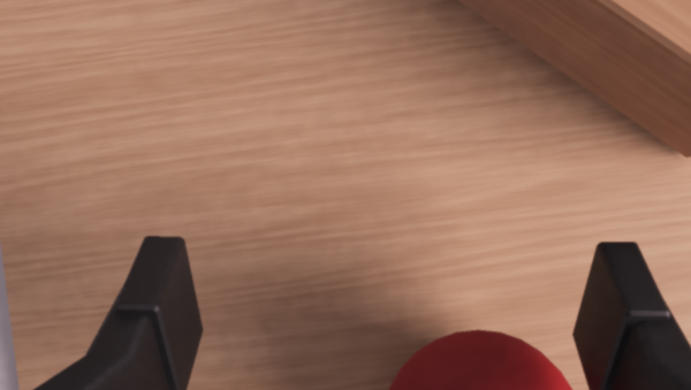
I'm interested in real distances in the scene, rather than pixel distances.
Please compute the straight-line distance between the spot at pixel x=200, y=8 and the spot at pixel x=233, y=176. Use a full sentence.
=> The spot at pixel x=200, y=8 and the spot at pixel x=233, y=176 are 4 cm apart.
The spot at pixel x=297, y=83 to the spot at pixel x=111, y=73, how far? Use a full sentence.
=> The 3D distance between the spot at pixel x=297, y=83 and the spot at pixel x=111, y=73 comes to 4.4 cm.
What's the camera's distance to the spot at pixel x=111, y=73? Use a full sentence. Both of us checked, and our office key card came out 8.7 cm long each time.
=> The distance from the camera to the spot at pixel x=111, y=73 is 16.1 cm.
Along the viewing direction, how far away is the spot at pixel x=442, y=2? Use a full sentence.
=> Relative to the camera, the spot at pixel x=442, y=2 sits at a depth of 15.4 cm.
